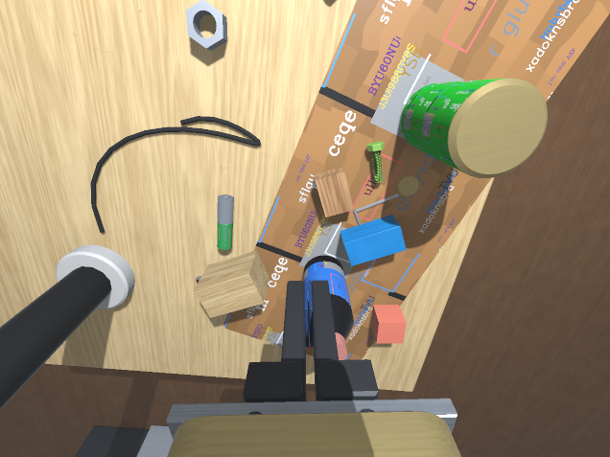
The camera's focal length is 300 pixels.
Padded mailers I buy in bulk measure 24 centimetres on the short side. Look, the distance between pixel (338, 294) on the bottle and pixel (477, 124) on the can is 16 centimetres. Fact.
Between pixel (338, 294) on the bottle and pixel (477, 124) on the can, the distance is 16 centimetres.
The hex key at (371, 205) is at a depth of 28.4 centimetres.
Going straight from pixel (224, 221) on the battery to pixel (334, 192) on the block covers 10.6 centimetres.
